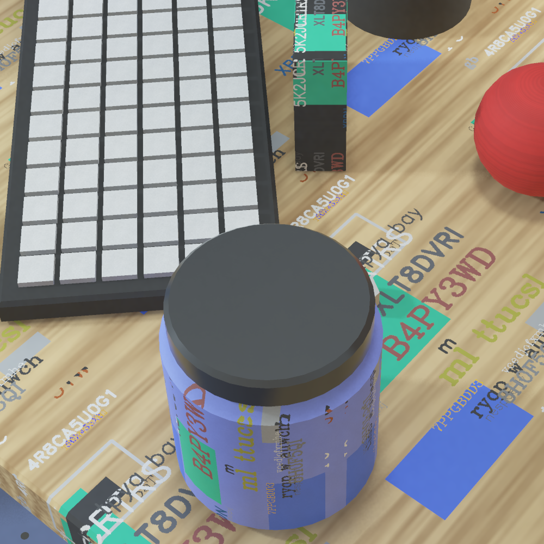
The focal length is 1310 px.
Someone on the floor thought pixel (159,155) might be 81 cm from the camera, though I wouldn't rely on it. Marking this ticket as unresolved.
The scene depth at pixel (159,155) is 64 cm.
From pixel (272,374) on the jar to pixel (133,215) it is 19 cm.
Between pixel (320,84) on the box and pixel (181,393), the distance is 20 cm.
